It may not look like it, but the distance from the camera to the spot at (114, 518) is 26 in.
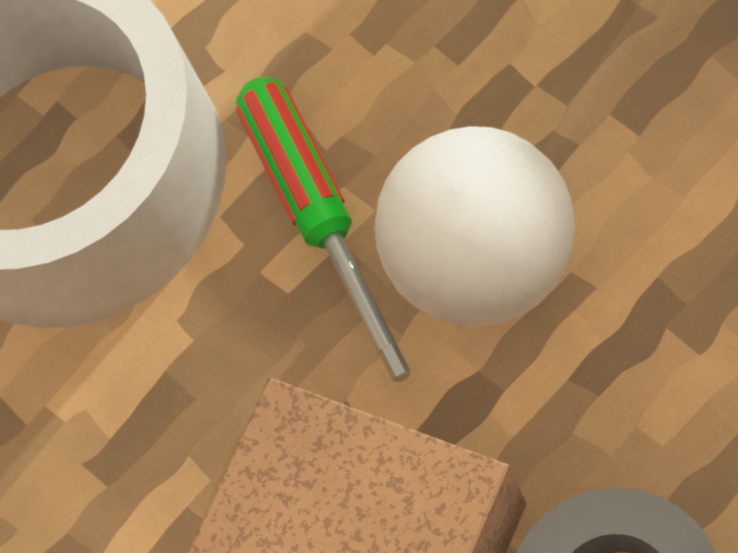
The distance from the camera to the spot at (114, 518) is 26 in.
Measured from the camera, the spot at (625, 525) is 24.2 in away.
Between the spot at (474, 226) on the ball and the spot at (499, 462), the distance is 2.4 in.
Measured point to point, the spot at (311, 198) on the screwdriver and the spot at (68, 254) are 2.8 in apart.
